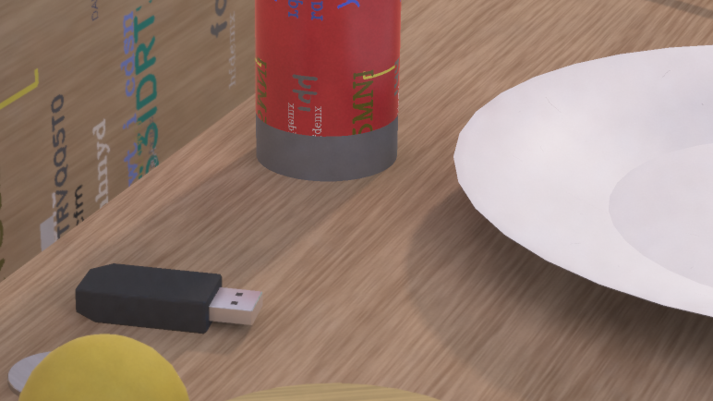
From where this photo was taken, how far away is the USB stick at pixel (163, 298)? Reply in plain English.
Measured from the camera, the USB stick at pixel (163, 298) is 56.4 cm away.
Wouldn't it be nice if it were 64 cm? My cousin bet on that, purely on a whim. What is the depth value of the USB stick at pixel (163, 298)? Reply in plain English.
The distance from the camera to the USB stick at pixel (163, 298) is 56.4 cm.
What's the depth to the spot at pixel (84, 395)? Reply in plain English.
The camera sees the spot at pixel (84, 395) at a depth of 46.4 cm.
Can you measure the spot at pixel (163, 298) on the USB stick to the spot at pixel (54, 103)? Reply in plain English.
Taking depth into account, the spot at pixel (163, 298) on the USB stick and the spot at pixel (54, 103) are 49.9 cm apart.
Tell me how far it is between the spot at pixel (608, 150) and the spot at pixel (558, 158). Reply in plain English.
Going straight from the spot at pixel (608, 150) to the spot at pixel (558, 158) covers 2.3 cm.
